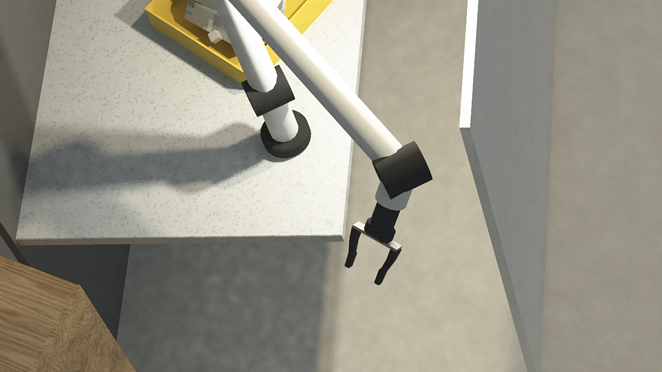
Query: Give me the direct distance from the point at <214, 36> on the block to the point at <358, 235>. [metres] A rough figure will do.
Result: ~0.8 m
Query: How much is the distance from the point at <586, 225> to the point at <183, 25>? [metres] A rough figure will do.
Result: ~1.1 m
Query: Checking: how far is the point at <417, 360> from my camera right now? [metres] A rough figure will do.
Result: ~5.3 m
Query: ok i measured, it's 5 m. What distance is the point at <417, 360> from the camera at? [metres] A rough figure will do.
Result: 5 m
